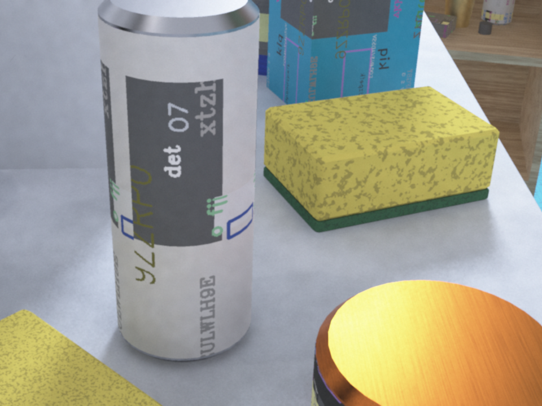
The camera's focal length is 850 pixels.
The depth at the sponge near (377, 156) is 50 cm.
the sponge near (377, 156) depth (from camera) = 50 cm.
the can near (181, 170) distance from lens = 35 cm.
